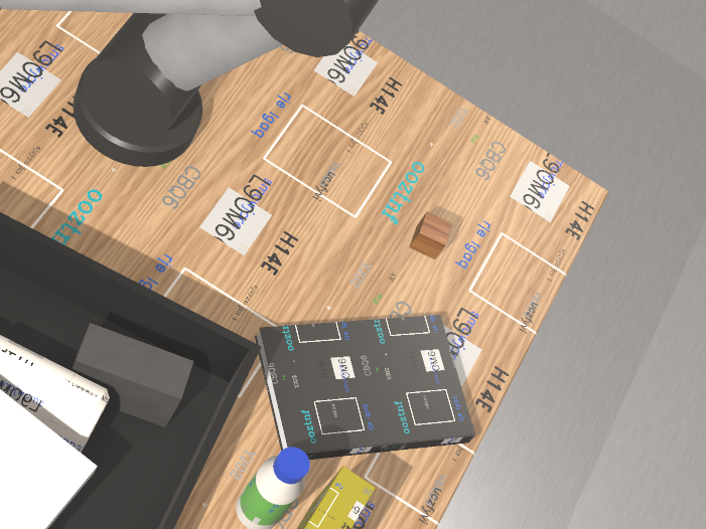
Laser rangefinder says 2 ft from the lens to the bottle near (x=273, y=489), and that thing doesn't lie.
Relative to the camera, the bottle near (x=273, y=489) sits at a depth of 2 ft.
